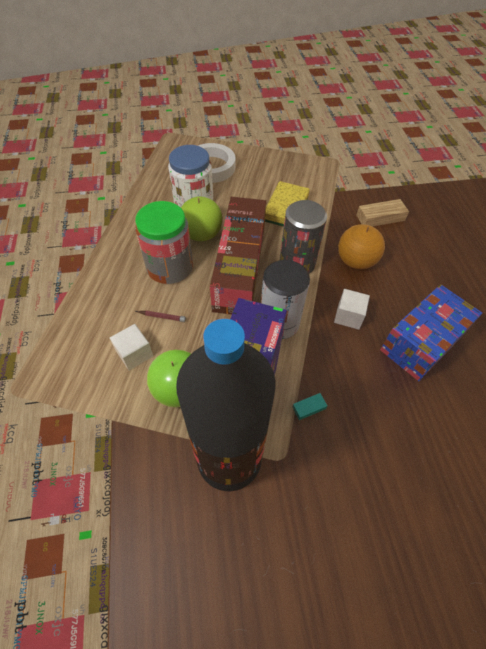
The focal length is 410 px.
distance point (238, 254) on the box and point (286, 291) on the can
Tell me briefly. From point (238, 254) on the box to point (286, 291) on the can it is 14.4 centimeters.
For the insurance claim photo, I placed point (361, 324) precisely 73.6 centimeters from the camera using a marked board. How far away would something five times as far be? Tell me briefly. That would be 368 centimeters.
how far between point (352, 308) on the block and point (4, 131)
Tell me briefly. Taking depth into account, point (352, 308) on the block and point (4, 131) are 248.1 centimeters apart.
